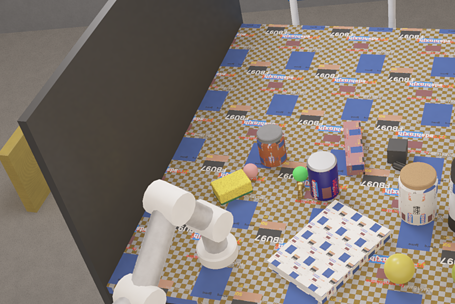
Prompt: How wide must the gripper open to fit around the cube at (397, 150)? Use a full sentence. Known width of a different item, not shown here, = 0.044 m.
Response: For the cube at (397, 150), the width is 0.05 m.

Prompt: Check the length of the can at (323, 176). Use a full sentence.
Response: The overall length of the can at (323, 176) works out to 0.13 m.

